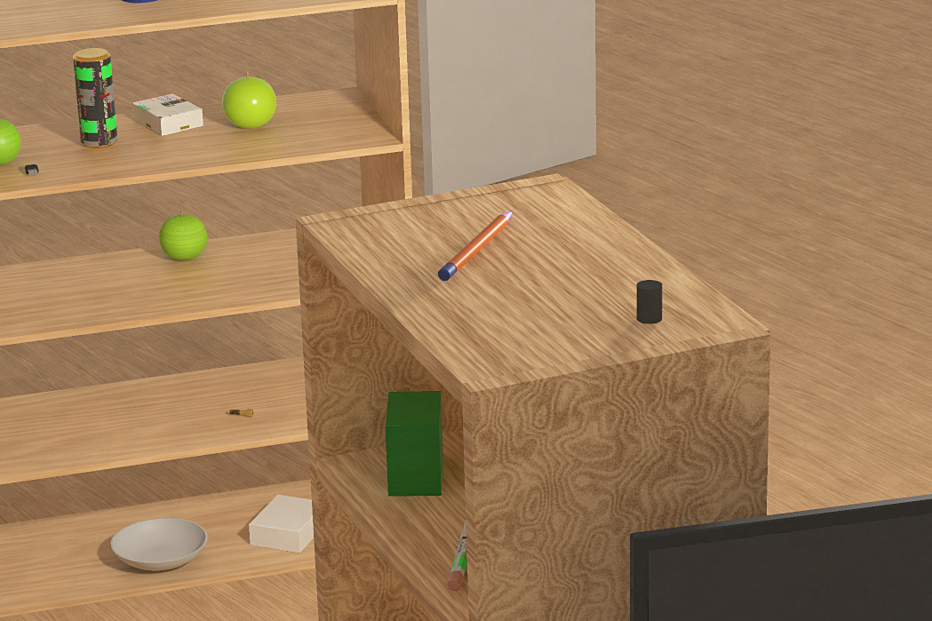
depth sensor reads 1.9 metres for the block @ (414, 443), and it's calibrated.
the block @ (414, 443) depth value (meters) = 1.9
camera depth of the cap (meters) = 1.7
